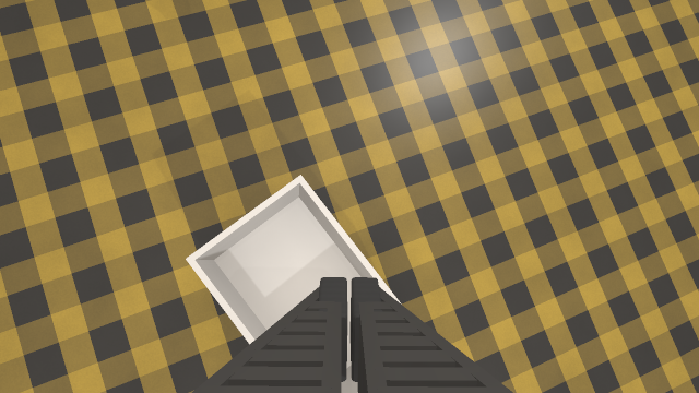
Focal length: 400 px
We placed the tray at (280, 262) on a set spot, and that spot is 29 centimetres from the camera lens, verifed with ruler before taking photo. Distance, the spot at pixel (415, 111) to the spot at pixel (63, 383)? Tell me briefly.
Straight line: 31.5 centimetres.

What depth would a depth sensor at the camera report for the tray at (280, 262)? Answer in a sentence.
I'll go with the given 29 centimetres.

